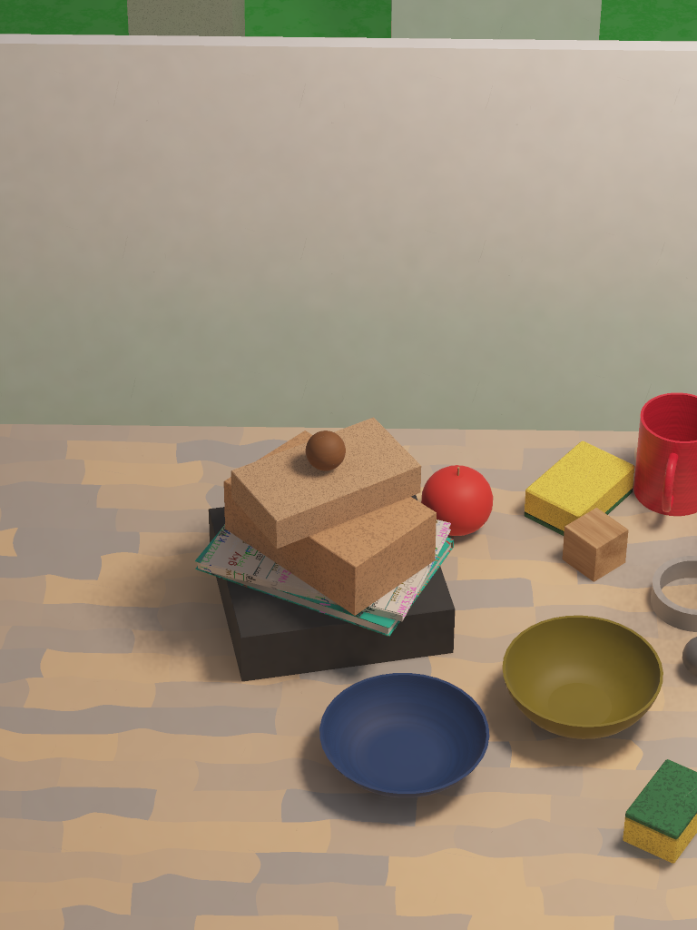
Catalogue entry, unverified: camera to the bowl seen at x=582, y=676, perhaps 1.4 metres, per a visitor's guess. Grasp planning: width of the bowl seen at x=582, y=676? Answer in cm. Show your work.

Depth: about 266.9 cm
Edges: (504, 677), (662, 677)
Span in pixels = 662 - 504 = 158 px
Focal length: about 2710 px
Physical span = depth * span in pixels / focal length = 266.9 * 158 / 2710 = 15.6 cm
